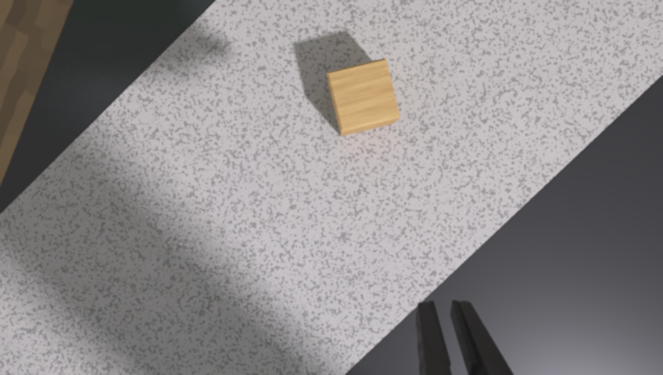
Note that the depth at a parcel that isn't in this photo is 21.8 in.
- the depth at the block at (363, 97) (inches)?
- Approximately 9.6 in
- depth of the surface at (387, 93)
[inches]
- Approximately 9.6 in
